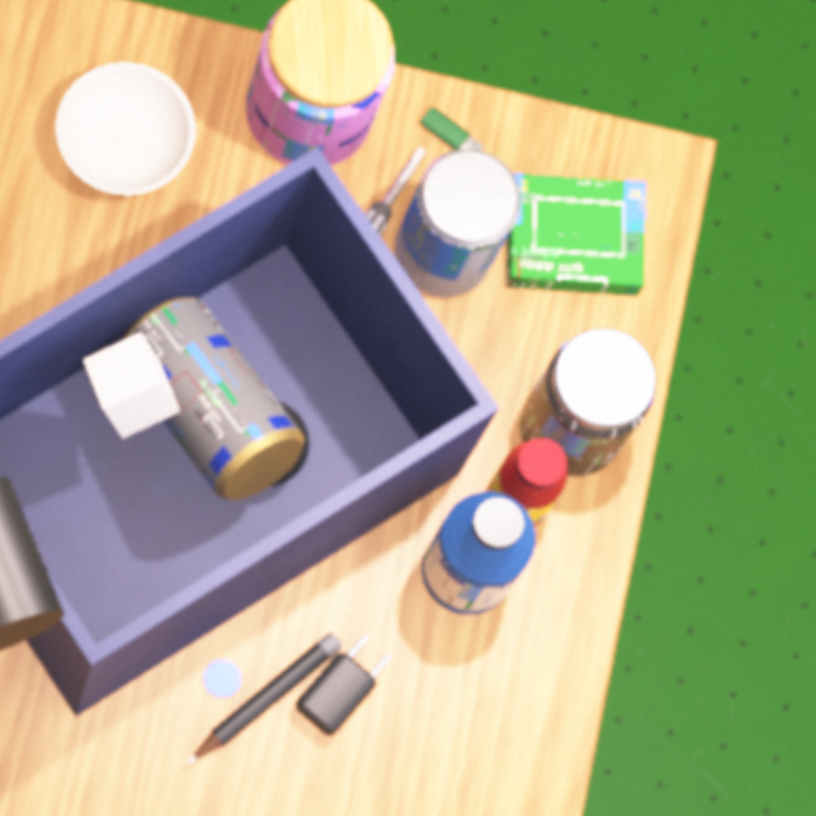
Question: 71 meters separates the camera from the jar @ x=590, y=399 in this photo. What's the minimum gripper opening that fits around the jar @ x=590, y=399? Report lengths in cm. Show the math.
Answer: 71 meters can't be right, so I'll go by the picture.
Distance ≈ 256.9 cm
Endpoints: (547, 367), (633, 431)
Size in pixels = √((633 − 547)² + (431 − 367)²) = 107 px
Focal length ≈ 4100 px
Real size = distance × size in pixels / focal length = 256.9 × 107 / 4100 = 6.7 cm
